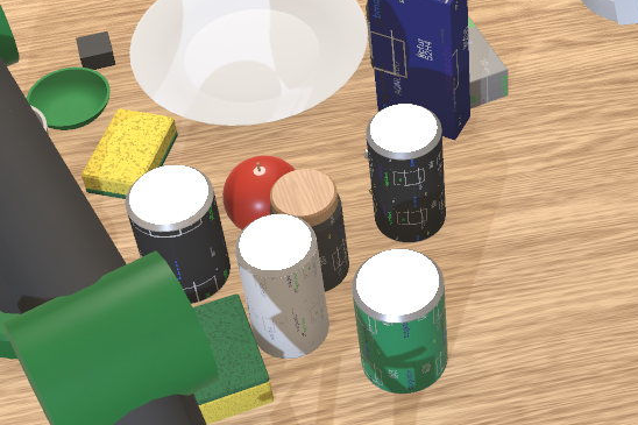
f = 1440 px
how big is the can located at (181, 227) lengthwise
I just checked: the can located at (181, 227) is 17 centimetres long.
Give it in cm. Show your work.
Physical size ≈ 17.0 cm (as stated)
Answer: 17.0 cm
